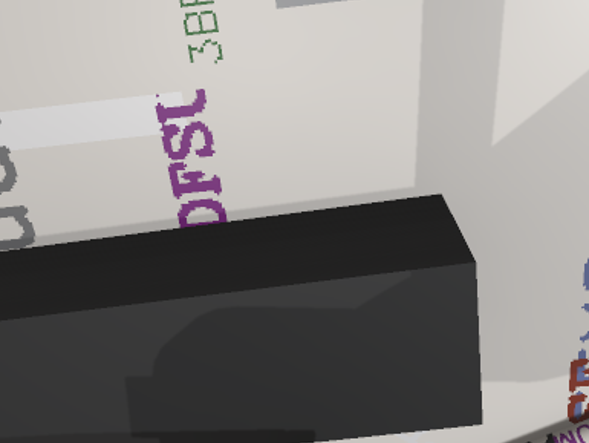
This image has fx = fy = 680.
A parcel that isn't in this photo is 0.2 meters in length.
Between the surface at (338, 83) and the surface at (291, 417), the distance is 0.074 meters.
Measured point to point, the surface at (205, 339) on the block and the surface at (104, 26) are 0.071 meters apart.
